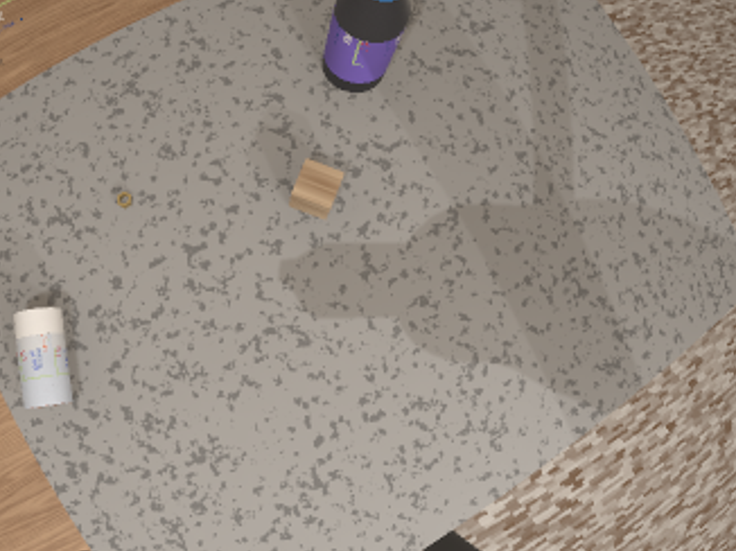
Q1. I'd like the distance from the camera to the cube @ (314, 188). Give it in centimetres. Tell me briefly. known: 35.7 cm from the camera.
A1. According to the information above, 35.7 cm.

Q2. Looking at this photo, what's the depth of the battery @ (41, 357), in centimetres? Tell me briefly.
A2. 30 cm from the camera.

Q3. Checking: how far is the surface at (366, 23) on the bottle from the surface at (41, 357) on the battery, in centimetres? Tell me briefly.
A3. Straight line: 28.3 cm.

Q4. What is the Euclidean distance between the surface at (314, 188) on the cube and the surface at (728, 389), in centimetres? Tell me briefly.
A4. It comes to 158.8 cm.

